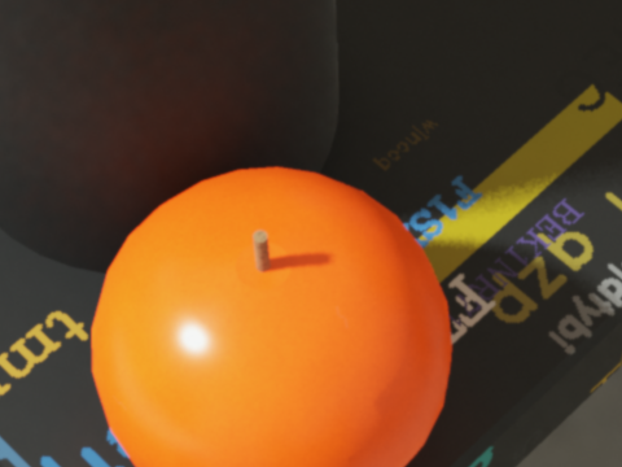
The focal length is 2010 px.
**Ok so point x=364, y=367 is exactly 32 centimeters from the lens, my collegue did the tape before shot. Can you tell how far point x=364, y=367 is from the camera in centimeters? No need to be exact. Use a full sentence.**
Point x=364, y=367 is at a depth of 32 centimeters.

